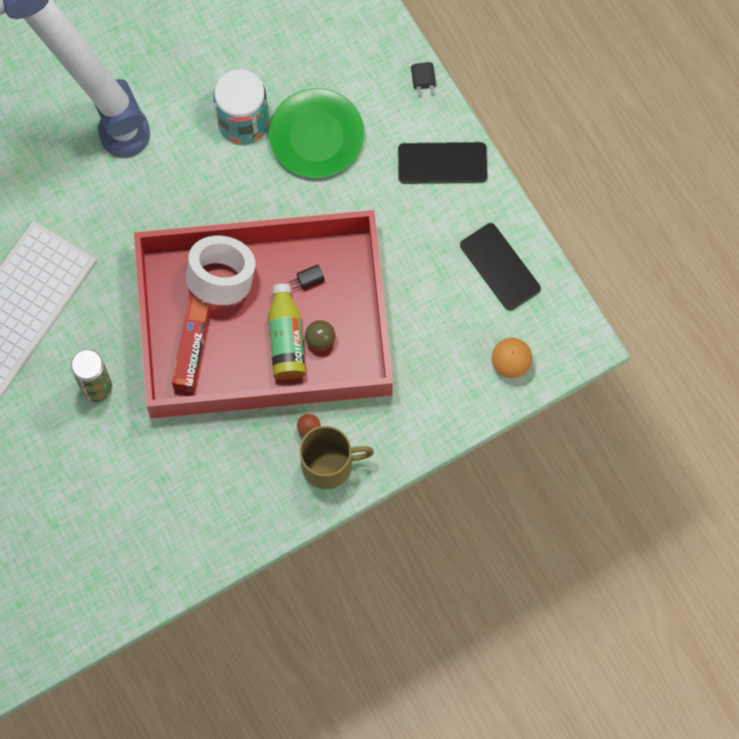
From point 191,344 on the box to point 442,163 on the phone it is 0.53 m.
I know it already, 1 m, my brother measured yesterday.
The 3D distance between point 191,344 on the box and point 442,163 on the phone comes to 1 m.
